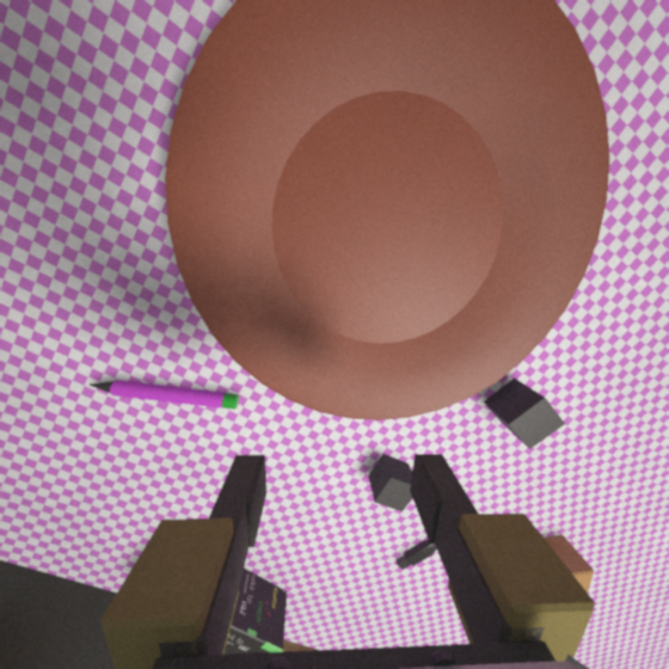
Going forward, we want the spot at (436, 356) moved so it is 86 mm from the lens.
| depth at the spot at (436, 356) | 206 mm. |
